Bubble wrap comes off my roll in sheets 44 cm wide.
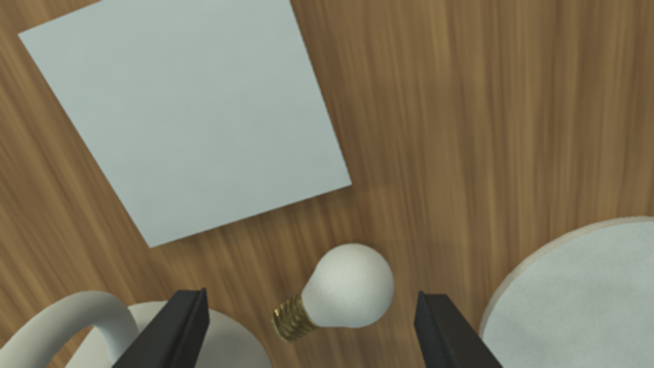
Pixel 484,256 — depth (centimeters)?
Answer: About 14.9 cm.
